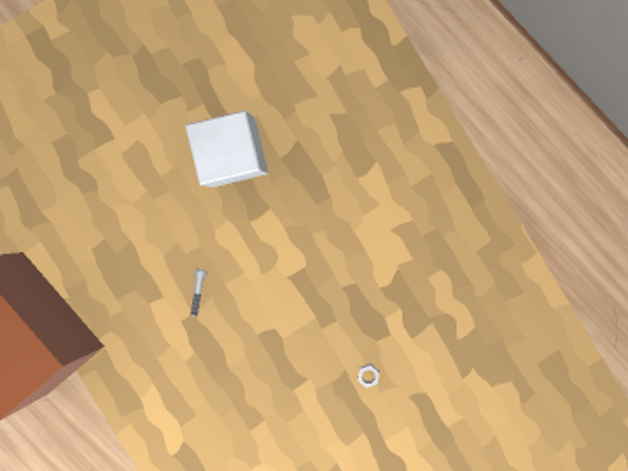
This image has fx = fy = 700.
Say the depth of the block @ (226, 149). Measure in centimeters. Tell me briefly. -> About 42.5 cm from the camera.
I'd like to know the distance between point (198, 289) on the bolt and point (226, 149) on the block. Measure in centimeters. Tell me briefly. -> roughly 9.5 cm
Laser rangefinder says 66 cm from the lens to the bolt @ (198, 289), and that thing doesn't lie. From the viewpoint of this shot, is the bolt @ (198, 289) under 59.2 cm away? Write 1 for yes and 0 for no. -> 0
